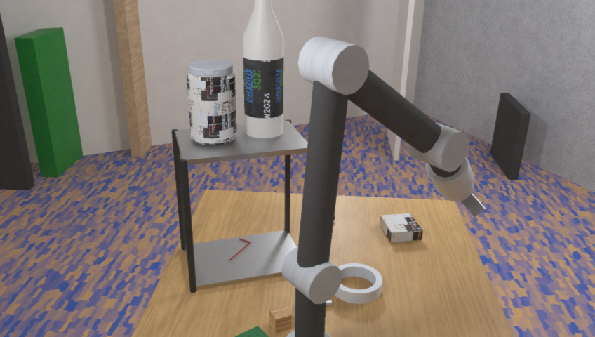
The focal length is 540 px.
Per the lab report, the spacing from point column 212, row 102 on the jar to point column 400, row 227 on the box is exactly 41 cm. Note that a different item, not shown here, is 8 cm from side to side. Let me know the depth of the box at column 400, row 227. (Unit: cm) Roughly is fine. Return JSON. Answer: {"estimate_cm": 94}
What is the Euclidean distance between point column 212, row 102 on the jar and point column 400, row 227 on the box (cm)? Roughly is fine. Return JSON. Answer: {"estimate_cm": 41}
